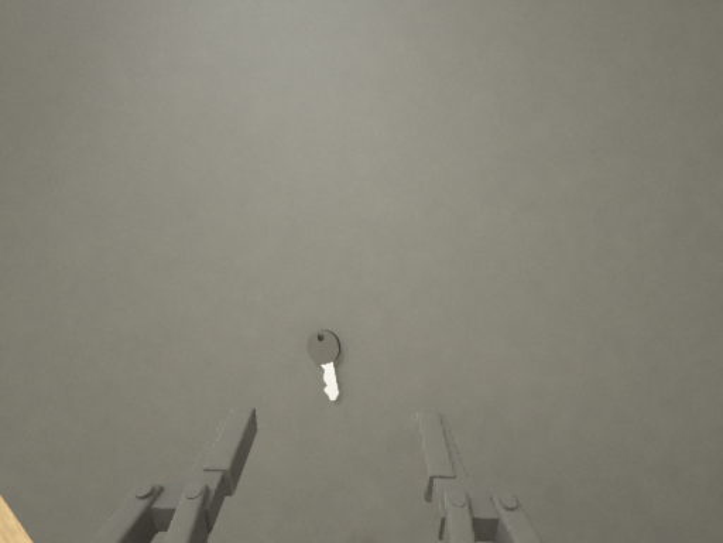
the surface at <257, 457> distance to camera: 0.211 m
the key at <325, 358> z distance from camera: 0.199 m
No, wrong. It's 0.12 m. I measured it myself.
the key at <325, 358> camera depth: 0.12 m
